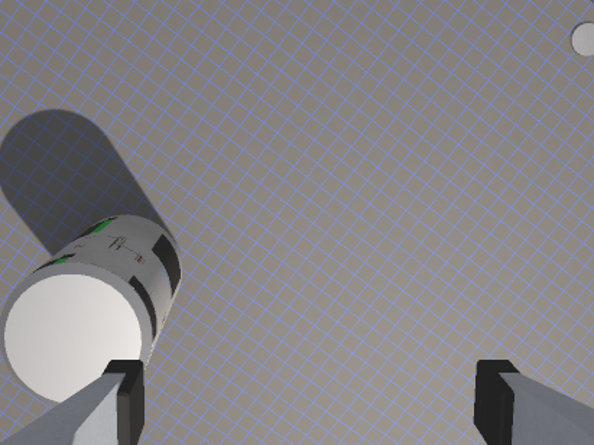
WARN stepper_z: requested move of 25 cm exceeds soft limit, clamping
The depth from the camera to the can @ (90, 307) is 28.7 cm.
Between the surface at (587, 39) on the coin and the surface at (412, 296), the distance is 18.5 cm.
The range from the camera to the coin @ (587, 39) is 39.6 cm.
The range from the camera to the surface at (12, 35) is 38 cm.
